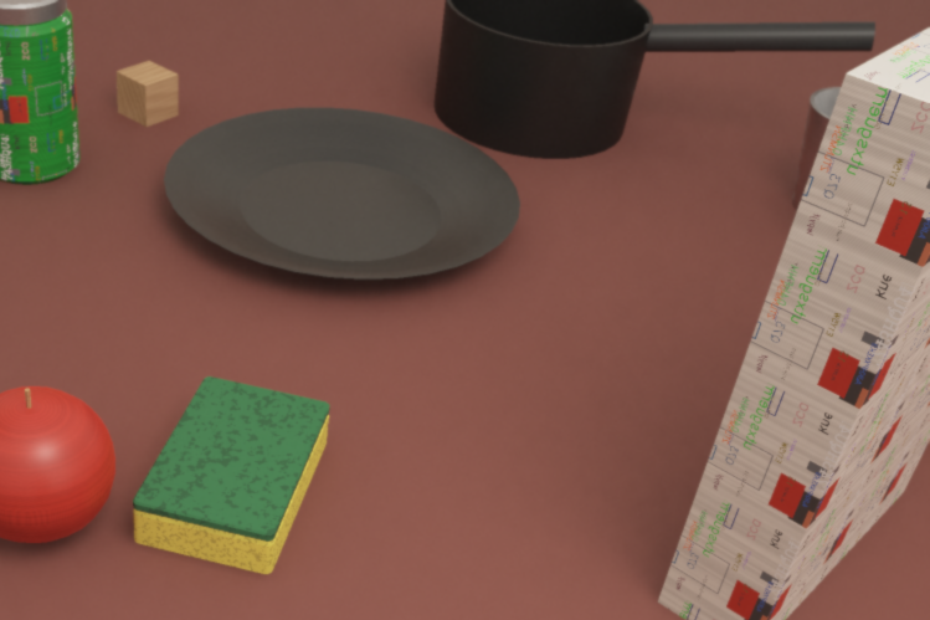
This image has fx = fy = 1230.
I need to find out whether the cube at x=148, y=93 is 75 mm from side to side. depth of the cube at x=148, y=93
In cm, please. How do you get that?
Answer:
Real size ≈ 4.9 cm
Endpoints: (117, 93), (178, 93)
Size in pixels = 178 - 117 = 61 px
Depth = focal length * real size / size in pixels = 1230 * 4.9 / 61 = 98.8 cm
